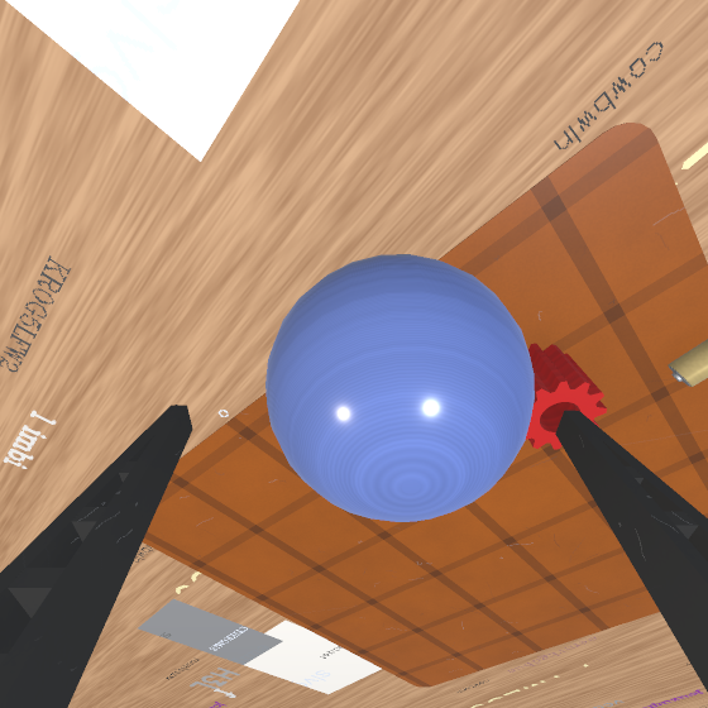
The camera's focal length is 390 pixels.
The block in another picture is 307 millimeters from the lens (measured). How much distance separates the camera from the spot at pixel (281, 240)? Roughly 124 millimeters.
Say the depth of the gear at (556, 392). Roughly 125 millimeters.
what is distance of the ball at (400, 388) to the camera Roughly 74 millimeters.
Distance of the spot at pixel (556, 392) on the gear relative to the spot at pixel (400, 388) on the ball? Roughly 75 millimeters.
